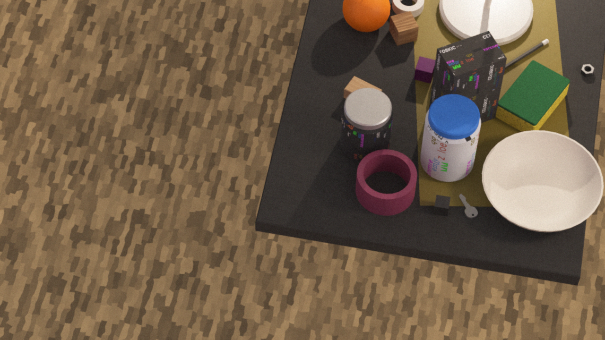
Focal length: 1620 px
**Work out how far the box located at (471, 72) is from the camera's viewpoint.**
2.56 m

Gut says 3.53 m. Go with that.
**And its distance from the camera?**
2.56 m

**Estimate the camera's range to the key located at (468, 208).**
2.6 m

